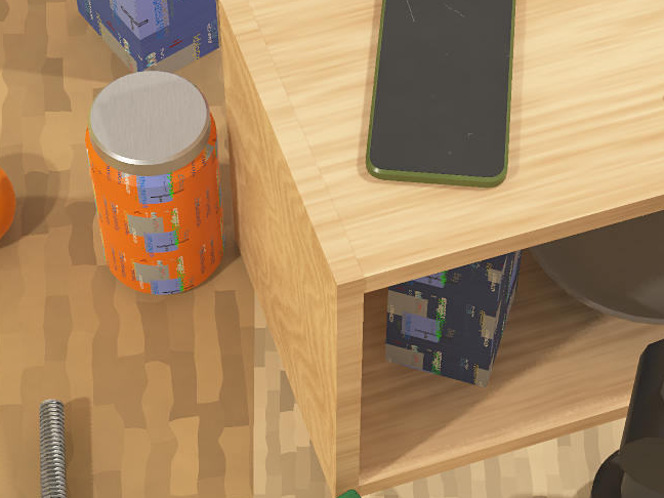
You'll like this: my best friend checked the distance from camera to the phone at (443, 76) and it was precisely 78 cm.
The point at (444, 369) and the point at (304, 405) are 7 cm apart.
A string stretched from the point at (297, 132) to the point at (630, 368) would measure 23.4 cm.
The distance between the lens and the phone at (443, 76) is 78 cm.
